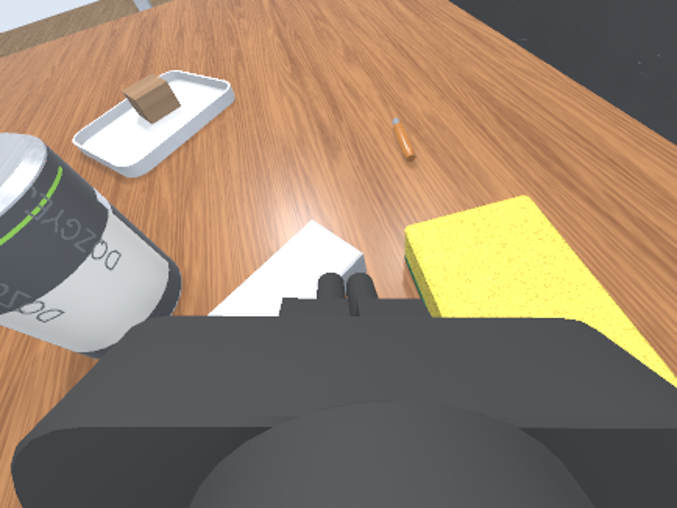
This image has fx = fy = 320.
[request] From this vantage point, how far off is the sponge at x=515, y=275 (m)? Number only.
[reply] 0.146
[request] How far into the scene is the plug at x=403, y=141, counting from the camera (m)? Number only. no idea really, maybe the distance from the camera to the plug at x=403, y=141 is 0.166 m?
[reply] 0.237
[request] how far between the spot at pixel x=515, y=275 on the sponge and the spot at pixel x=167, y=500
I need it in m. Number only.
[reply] 0.145
